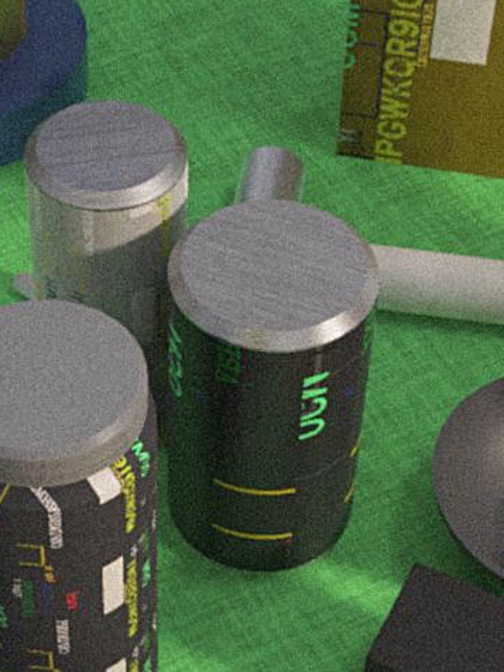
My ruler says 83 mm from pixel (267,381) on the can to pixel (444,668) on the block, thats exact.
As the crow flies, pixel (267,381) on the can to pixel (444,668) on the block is 83 mm.
